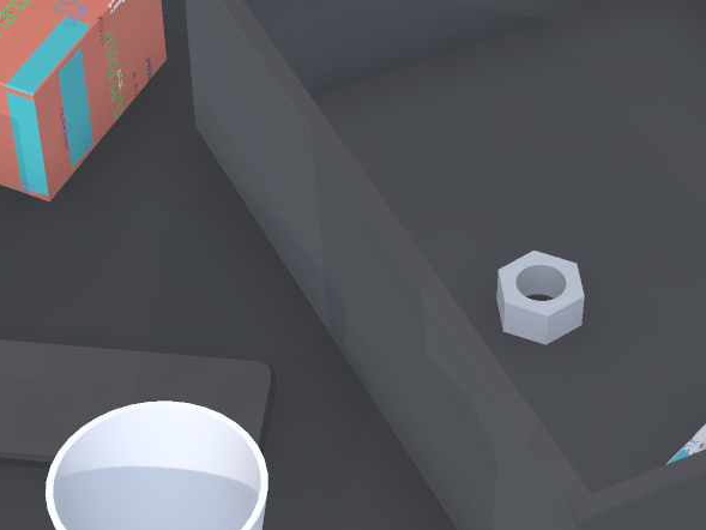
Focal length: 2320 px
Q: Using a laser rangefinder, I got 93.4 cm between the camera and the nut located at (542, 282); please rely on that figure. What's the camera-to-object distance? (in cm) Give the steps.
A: Distance ≈ 93.4 cm (your figure)
There's nothing to calculate: the depth is 93.4 cm.
